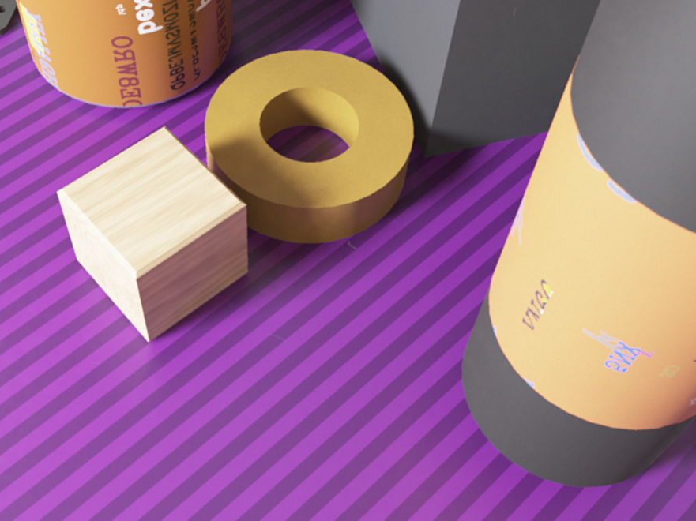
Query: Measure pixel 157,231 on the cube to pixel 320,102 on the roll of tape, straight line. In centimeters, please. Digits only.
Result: 8.8
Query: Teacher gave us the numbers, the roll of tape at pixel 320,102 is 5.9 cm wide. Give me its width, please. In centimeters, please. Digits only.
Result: 5.9
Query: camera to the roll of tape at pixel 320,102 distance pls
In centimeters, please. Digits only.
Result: 28.3
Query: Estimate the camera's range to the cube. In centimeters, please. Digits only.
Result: 22.6
